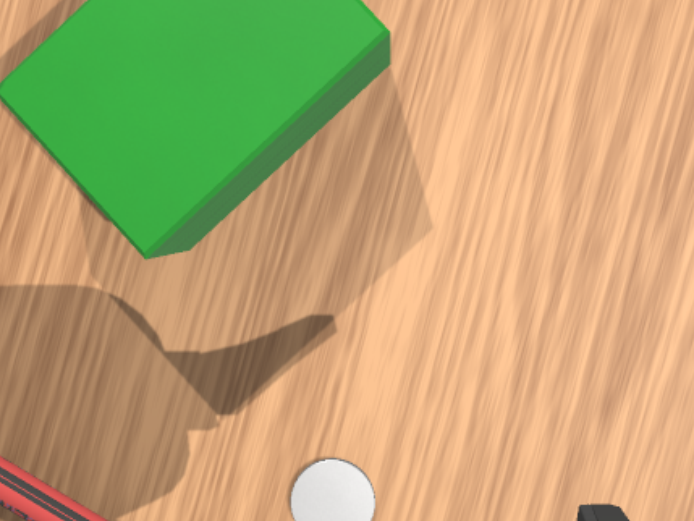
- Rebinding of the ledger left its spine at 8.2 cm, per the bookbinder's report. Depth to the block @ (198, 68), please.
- About 16.6 cm
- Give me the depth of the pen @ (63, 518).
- About 20.7 cm
